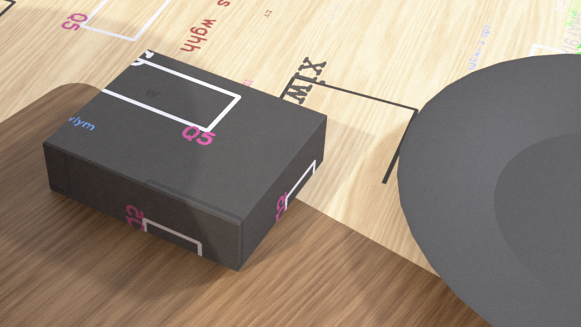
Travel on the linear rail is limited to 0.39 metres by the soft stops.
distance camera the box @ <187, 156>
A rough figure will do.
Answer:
Approximately 0.37 metres.
